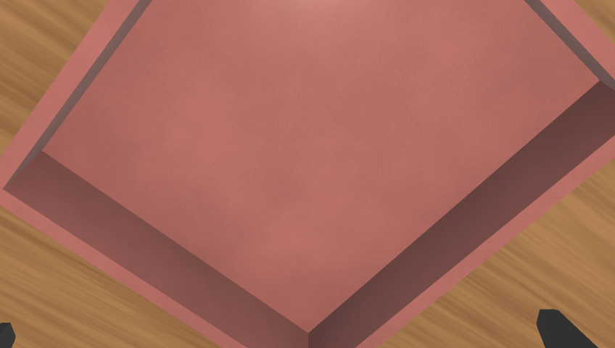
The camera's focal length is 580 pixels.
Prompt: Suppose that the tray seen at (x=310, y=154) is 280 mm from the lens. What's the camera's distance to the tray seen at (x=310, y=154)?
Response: 280 mm.

